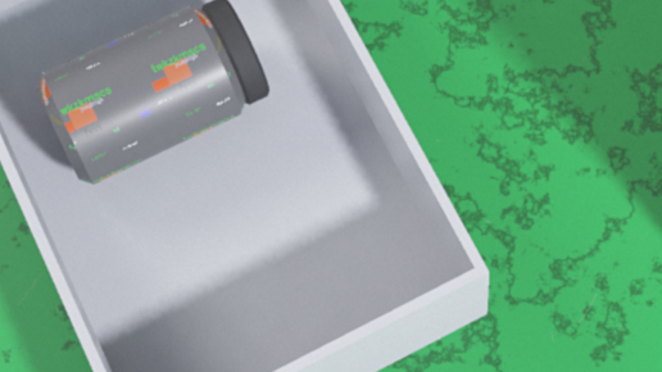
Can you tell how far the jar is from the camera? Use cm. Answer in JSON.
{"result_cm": 104.9}
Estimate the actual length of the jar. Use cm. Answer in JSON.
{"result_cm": 11.5}
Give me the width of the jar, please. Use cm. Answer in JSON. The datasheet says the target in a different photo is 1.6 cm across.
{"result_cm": 6.6}
